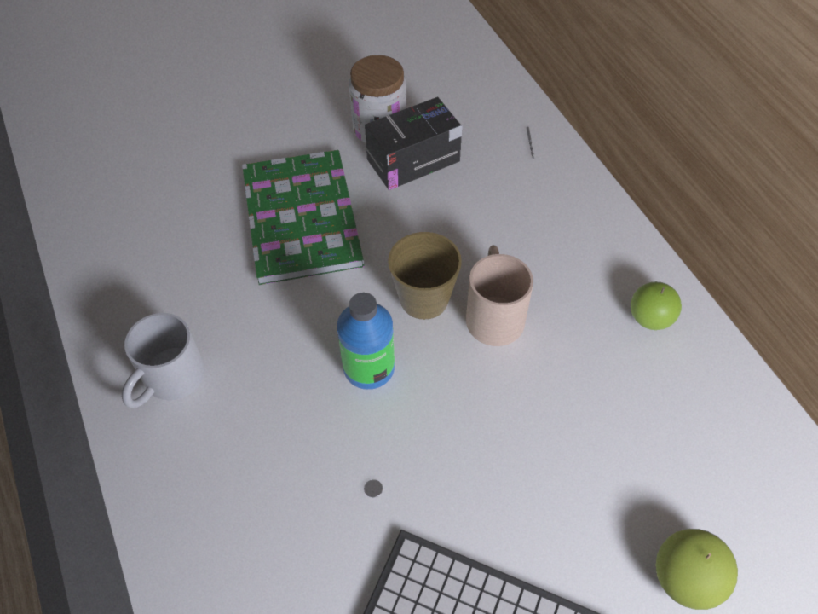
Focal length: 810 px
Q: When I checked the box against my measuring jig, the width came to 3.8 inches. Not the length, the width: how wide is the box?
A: 3.8 inches
